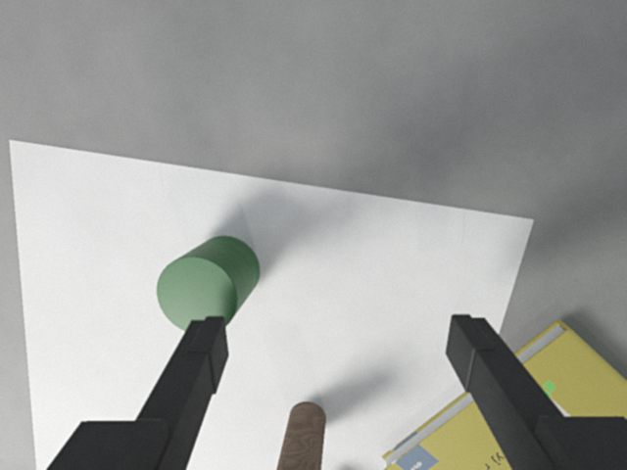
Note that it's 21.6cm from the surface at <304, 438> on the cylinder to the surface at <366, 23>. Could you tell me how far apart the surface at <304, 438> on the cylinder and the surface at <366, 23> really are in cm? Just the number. 21.6
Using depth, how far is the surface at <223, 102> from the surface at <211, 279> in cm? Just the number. 9.2
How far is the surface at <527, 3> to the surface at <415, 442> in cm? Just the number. 23.8
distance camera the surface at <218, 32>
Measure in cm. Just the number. 16.9
